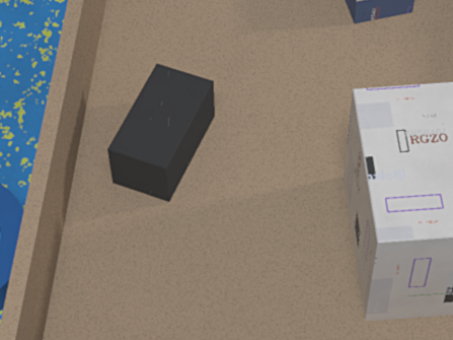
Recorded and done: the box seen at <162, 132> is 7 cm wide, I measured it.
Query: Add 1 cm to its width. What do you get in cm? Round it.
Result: 8 cm
